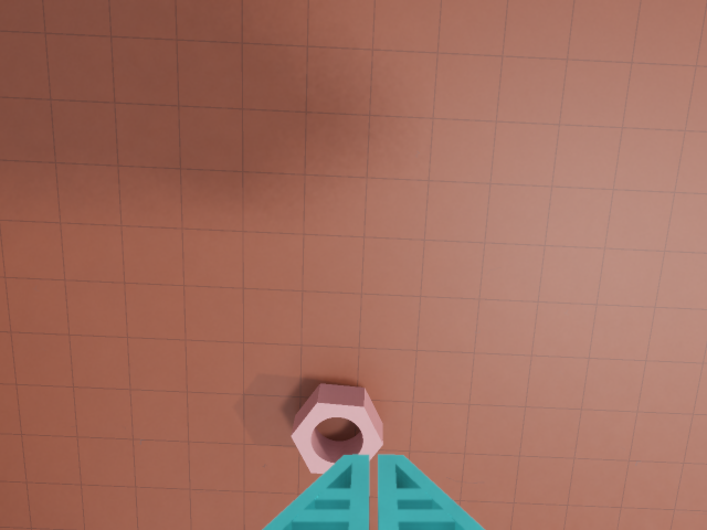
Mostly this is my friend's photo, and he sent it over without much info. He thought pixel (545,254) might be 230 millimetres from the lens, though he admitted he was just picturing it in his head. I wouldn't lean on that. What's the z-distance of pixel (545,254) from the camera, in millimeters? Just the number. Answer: 247
